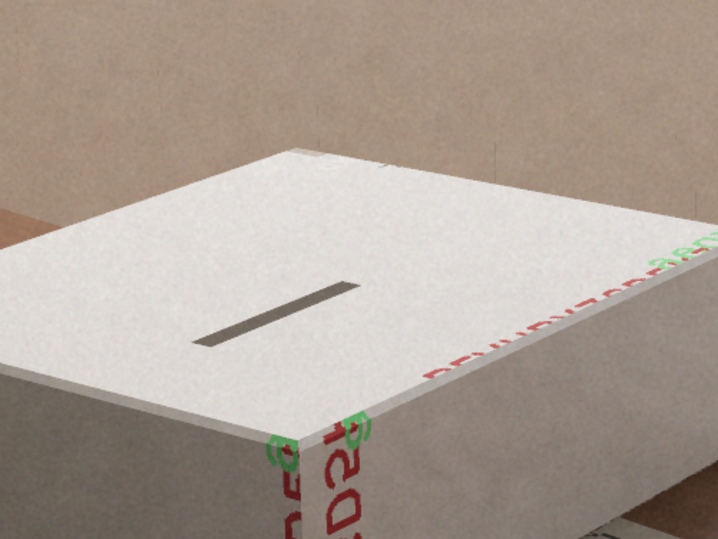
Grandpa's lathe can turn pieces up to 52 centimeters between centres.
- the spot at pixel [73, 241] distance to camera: 34.7 centimeters
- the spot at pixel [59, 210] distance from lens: 87.8 centimeters
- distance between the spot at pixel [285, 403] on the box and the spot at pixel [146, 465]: 1.6 centimeters
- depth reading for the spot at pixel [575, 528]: 32.2 centimeters
